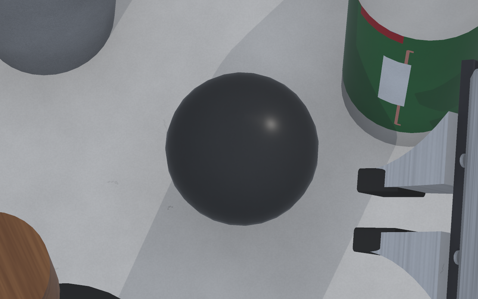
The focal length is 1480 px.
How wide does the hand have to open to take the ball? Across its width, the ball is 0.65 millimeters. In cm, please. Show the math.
0.65 millimeters can't be right, so I'll go by the picture.
Distance from the camera: about 63.1 cm
Opposite edges: (167, 160), (317, 137)
Size in pixels = sqrt((317 - 167)^2 + (160 - 137)^2) = 152 px
True size = distance from the camera * size in pixels / focal length = 63.1 * 152 / 1480 = 6.5 cm
